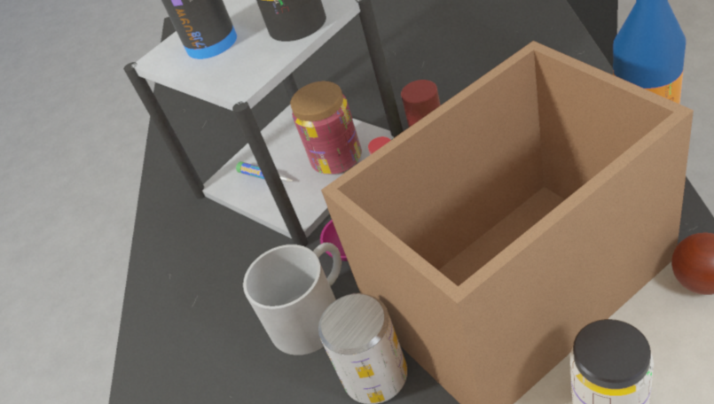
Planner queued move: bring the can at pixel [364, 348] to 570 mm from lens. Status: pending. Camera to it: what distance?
705 mm
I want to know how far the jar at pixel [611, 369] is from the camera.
628 mm
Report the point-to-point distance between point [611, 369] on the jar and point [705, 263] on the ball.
192 mm
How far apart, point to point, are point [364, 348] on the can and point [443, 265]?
215 mm
